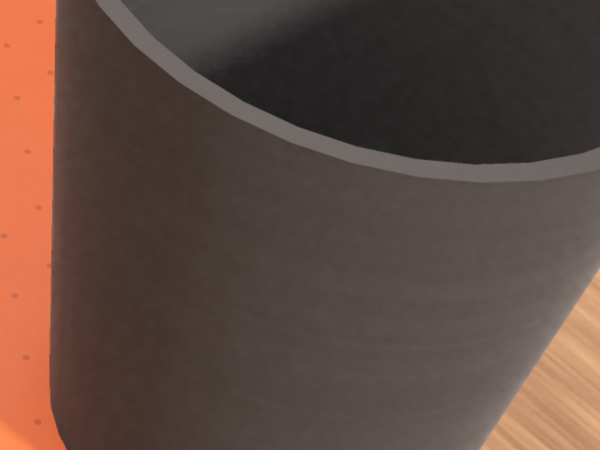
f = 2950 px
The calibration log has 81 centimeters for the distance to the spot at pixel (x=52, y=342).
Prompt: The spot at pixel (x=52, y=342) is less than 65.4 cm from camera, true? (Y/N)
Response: N

